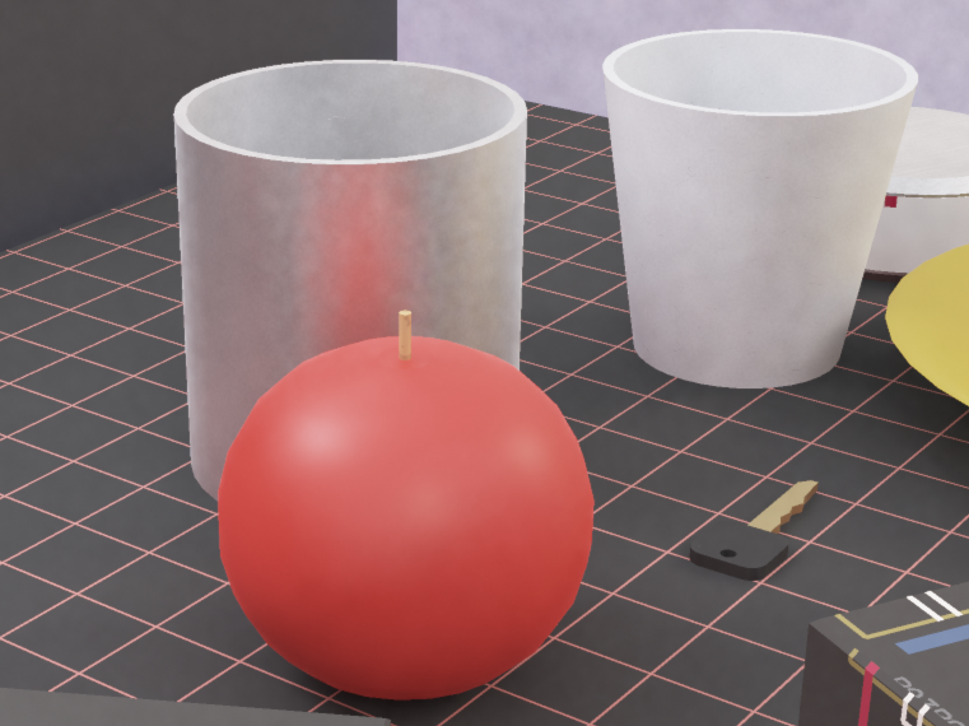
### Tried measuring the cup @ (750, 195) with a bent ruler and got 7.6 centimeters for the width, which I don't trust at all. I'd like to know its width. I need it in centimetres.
7.2 centimeters.

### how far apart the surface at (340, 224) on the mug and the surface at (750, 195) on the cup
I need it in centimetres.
13.6 centimeters.

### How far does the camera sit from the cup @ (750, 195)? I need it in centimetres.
57.1 centimeters.

